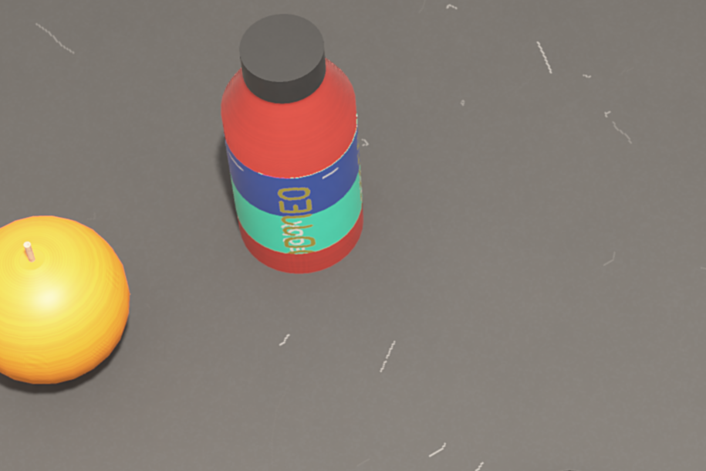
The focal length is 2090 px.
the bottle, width about 0.05m
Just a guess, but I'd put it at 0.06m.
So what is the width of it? about 0.05m
